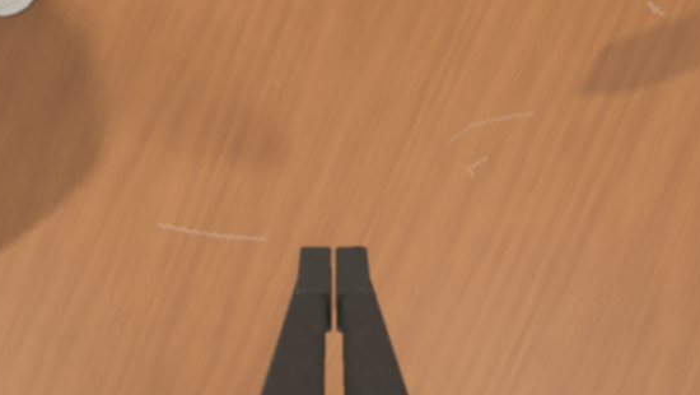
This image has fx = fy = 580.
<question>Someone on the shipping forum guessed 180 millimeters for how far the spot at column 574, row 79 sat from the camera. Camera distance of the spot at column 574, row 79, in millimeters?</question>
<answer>170 millimeters</answer>
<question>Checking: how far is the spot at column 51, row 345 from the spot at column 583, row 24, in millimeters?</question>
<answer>180 millimeters</answer>
